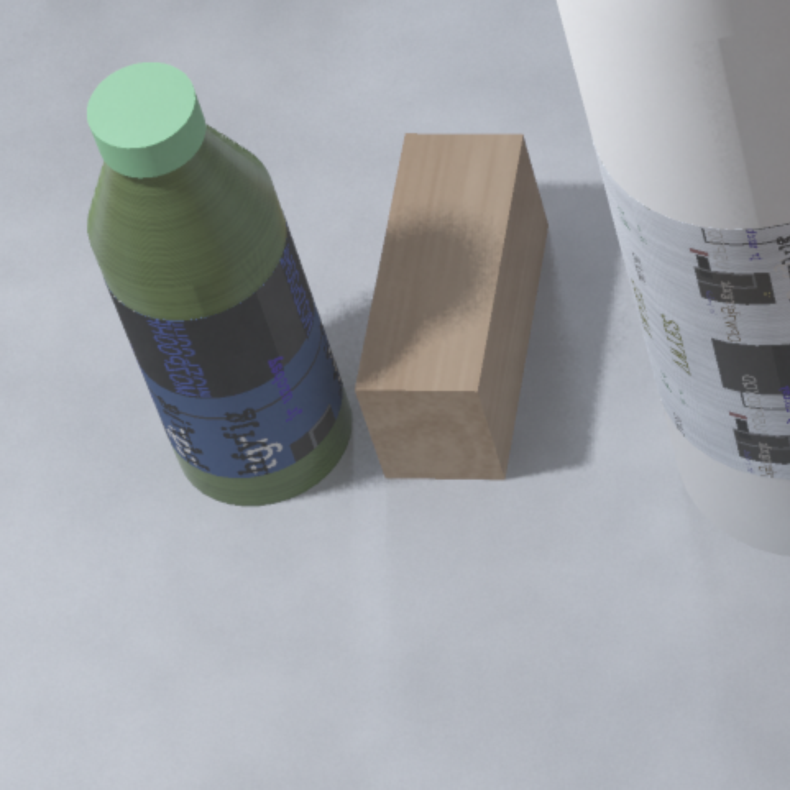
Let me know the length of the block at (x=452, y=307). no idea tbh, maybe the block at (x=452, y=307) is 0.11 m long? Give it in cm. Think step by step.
Distance ≈ 139.5 cm
Endpoints: (422, 478), (481, 133)
Apparent size = √((481 - 422)² + (478 - 133)²) = 350 px
Focal length ≈ 4740 px
Real size = distance × apparent size / focal length = 139.5 × 350 / 4740 = 10.3 cm
